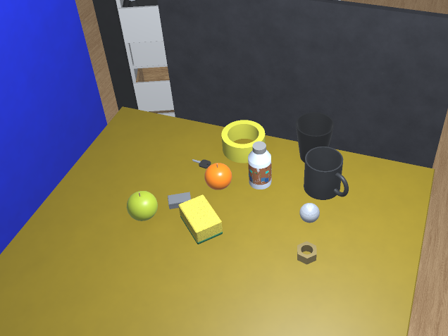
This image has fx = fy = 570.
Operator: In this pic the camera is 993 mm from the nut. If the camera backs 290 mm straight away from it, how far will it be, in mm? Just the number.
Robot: 1283
